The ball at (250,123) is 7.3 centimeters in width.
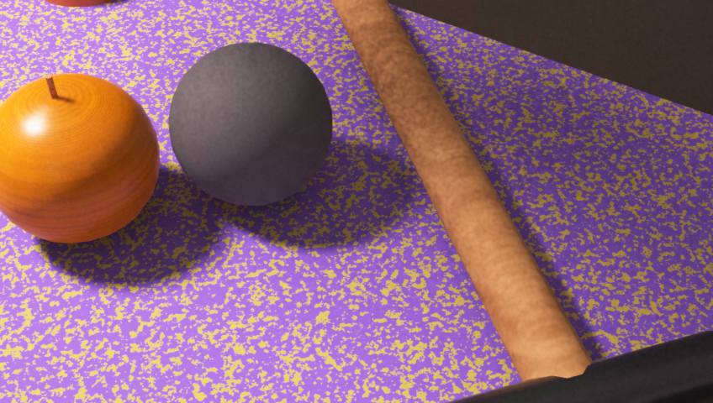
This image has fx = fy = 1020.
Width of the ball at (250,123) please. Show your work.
Physical size ≈ 7.3 cm (from the question)
There's nothing to calculate: the width is 7.3 cm.
